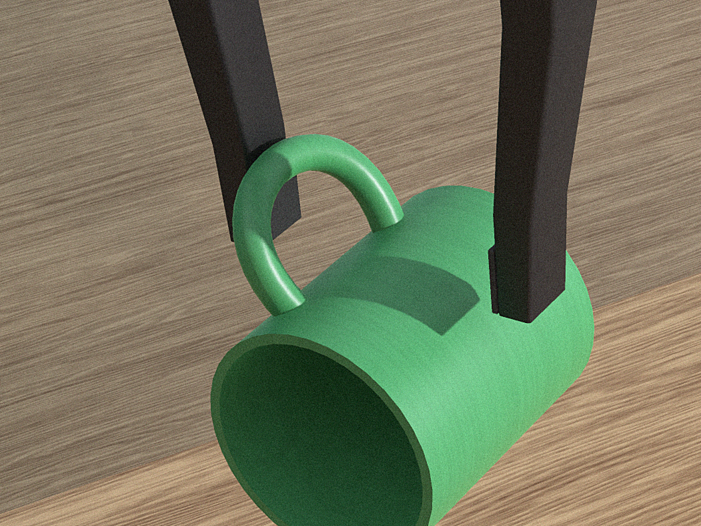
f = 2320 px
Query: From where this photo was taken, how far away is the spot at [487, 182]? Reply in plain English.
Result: Relative to the camera, the spot at [487, 182] sits at a depth of 2747 mm.
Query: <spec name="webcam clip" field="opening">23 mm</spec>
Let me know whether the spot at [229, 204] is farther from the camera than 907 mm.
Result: No
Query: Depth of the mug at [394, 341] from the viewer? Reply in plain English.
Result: Seen from the camera, the mug at [394, 341] lies at a depth of 585 mm.
